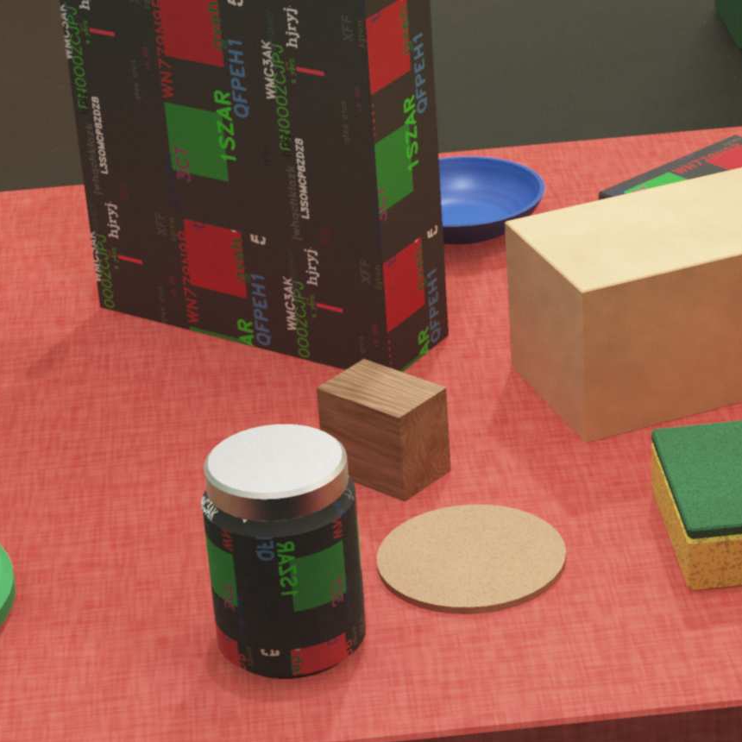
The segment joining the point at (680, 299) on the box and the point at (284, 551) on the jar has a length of 11.7 inches.
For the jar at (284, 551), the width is 2.7 inches.
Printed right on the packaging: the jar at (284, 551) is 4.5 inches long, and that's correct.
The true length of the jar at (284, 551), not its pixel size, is 4.5 inches.
